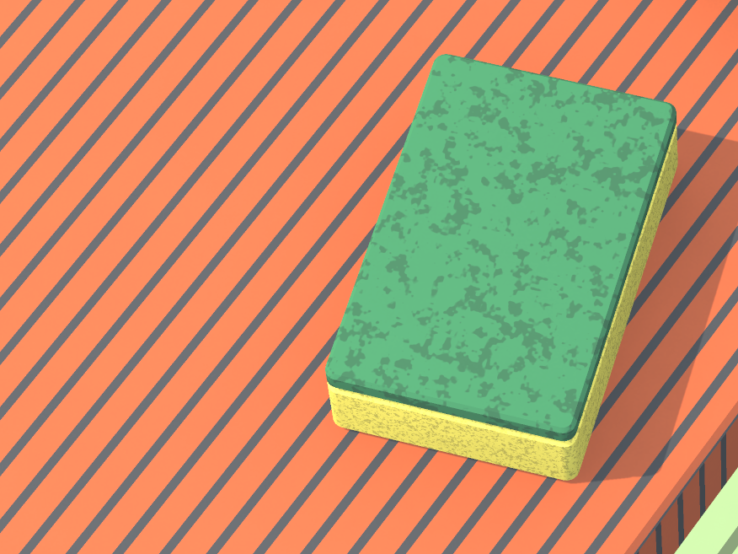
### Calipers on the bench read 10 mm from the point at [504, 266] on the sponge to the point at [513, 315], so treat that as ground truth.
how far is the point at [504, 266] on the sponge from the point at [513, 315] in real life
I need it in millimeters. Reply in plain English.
Straight-line distance, the point at [504, 266] on the sponge to the point at [513, 315]: 10 mm.

